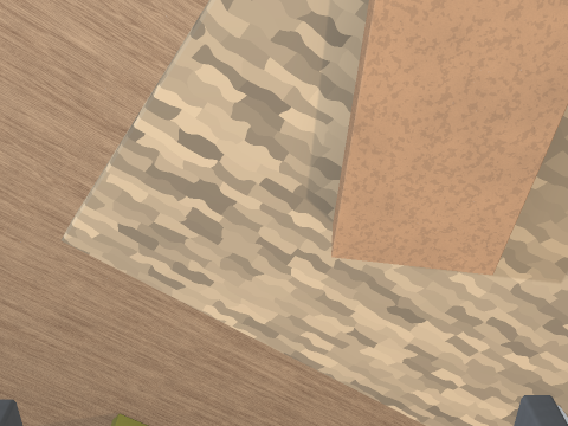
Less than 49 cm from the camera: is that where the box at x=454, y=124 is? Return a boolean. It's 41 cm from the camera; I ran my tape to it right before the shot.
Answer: True.
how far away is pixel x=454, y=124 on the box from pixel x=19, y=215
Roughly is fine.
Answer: The direct distance between pixel x=454, y=124 on the box and pixel x=19, y=215 works out to 151 cm.
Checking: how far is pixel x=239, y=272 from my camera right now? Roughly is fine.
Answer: Pixel x=239, y=272 has a depth from the camera of 59 cm.
